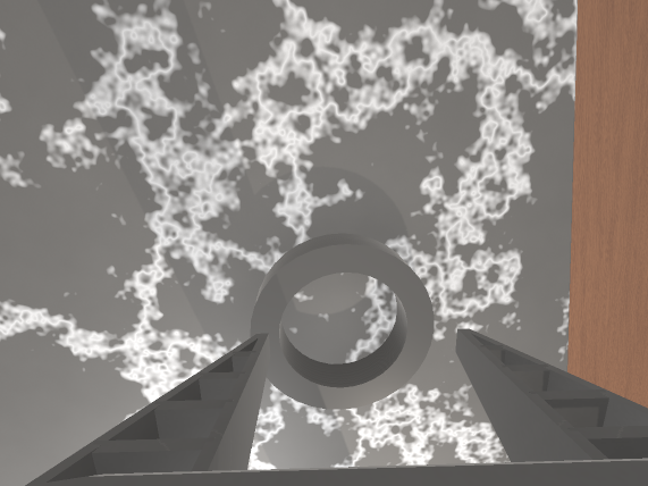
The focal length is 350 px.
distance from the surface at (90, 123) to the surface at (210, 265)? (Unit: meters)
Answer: 0.097
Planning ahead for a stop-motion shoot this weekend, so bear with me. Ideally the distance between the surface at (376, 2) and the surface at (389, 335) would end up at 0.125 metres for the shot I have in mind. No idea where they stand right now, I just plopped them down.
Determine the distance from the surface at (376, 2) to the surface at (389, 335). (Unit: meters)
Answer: 0.194
